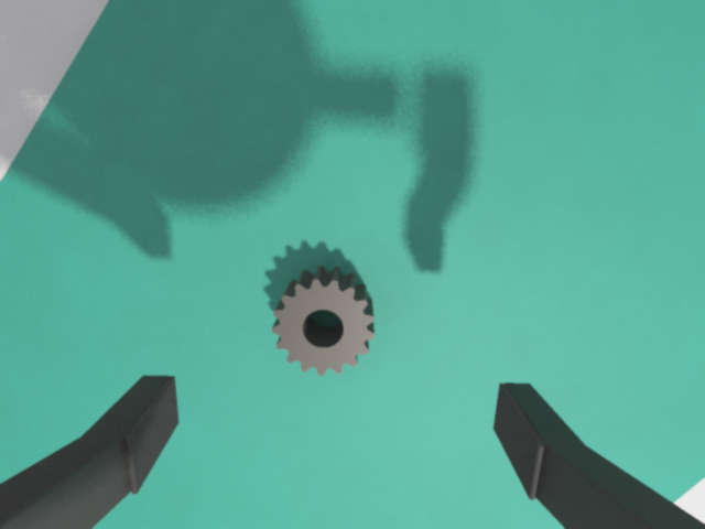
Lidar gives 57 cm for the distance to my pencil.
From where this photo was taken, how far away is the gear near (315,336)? 16.3 cm
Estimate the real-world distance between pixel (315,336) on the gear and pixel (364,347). 2 cm
